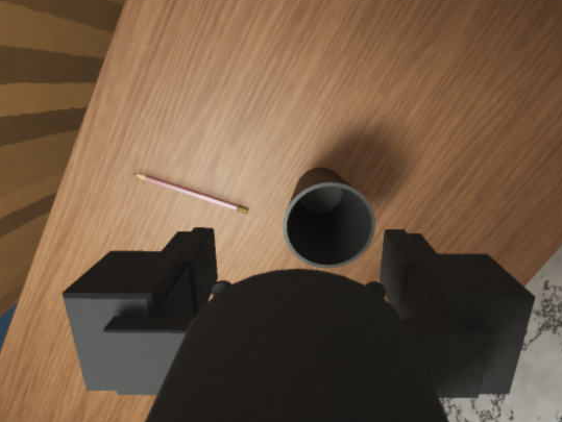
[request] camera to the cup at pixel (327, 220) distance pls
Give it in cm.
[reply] 35.3cm.
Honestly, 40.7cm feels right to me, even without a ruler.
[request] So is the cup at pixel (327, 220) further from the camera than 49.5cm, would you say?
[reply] No.
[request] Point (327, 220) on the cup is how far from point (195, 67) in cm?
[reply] 19.3cm.
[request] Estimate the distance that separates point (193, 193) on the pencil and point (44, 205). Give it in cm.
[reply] 83.3cm.
